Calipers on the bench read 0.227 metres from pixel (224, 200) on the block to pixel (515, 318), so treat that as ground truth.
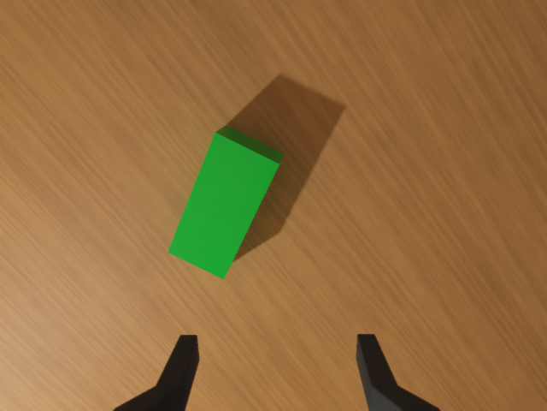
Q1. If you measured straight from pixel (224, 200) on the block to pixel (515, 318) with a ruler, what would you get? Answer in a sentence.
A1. A string stretched from pixel (224, 200) on the block to pixel (515, 318) would measure 0.227 metres.

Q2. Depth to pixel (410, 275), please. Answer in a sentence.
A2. Measured from the camera, pixel (410, 275) is 0.295 metres away.

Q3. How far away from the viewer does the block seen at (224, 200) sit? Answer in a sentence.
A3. The z-distance from the camera to the block seen at (224, 200) is 0.269 metres.

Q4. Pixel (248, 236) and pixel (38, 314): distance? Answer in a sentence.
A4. Taking depth into account, pixel (248, 236) and pixel (38, 314) are 0.219 metres apart.

